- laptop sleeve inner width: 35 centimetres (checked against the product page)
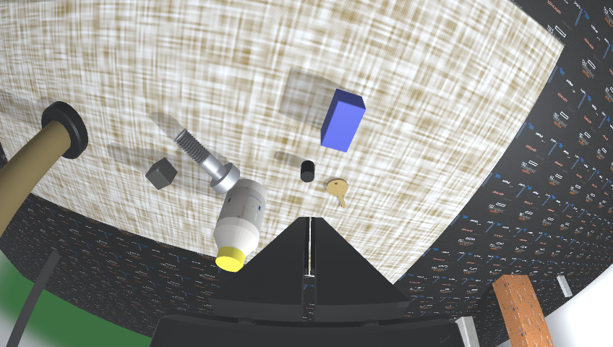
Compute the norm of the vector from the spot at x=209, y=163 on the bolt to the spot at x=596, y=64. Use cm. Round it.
Roughly 157 centimetres

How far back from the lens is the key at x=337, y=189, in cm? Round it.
Roughly 34 centimetres

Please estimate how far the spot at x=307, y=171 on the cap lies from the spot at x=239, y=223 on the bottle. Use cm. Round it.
Roughly 9 centimetres

